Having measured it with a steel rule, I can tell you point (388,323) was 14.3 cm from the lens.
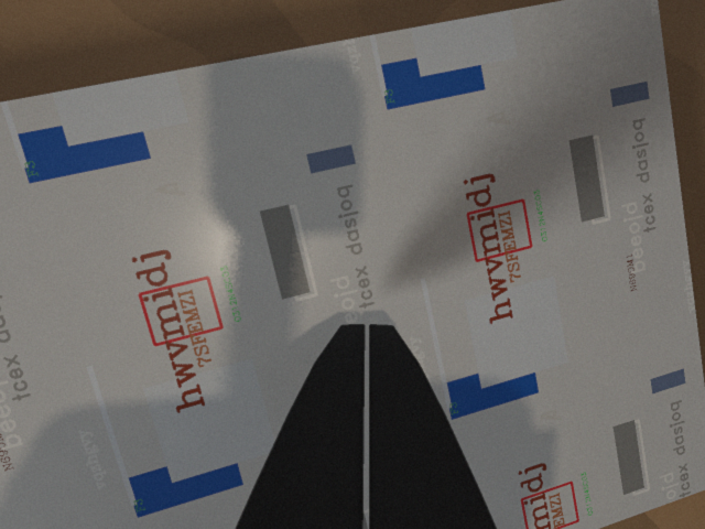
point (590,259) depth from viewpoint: 15.3 cm.
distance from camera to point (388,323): 14.3 cm.
